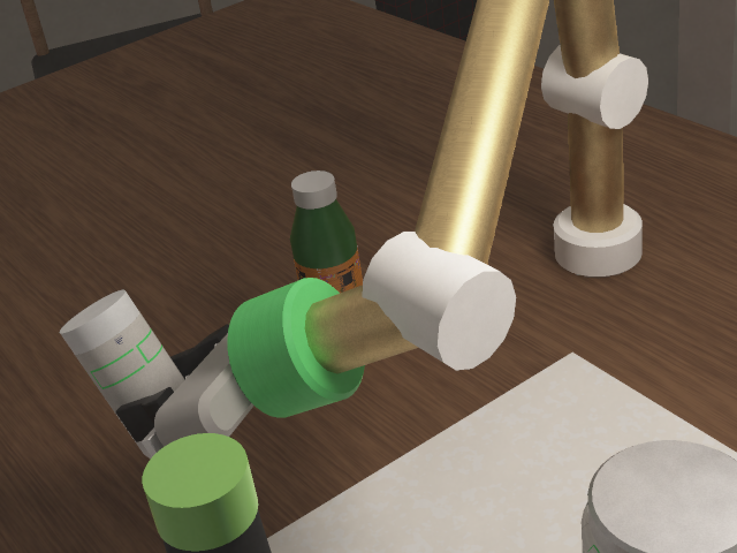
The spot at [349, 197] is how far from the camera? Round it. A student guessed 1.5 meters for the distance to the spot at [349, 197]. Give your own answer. 1.05 meters.
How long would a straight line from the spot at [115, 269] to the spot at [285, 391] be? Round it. 0.45 meters.
